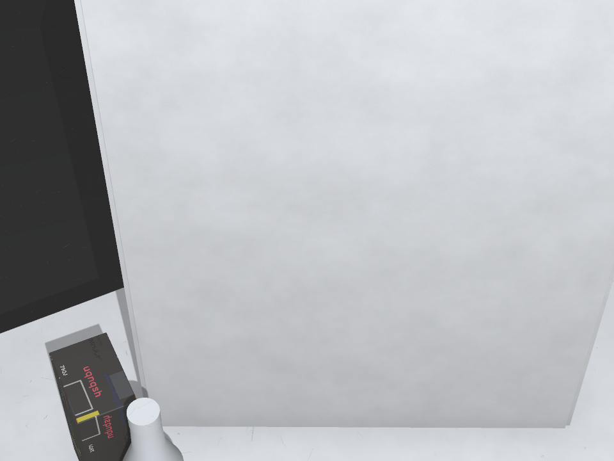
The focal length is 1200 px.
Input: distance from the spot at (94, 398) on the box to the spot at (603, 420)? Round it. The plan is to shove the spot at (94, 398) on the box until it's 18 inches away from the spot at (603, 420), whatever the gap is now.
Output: 23 inches
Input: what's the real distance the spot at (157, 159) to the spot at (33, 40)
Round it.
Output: 77 inches
